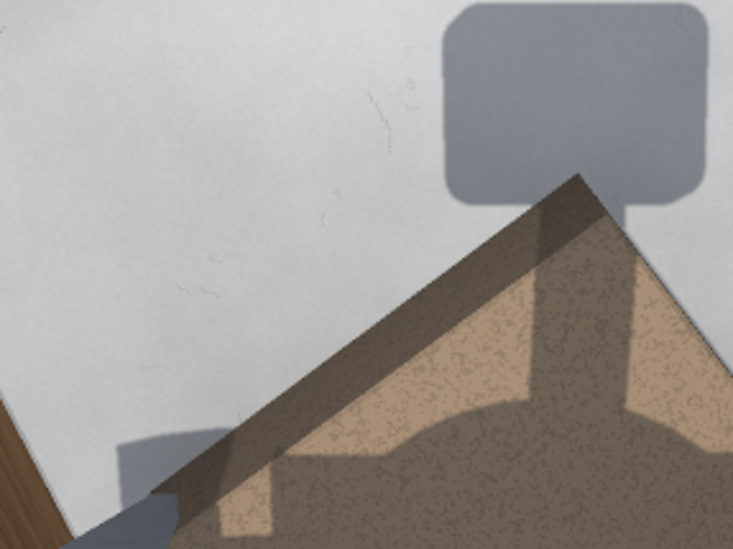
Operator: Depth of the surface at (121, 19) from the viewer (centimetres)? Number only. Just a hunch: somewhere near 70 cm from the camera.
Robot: 19.3
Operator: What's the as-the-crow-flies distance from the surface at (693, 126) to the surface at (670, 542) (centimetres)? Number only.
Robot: 7.5
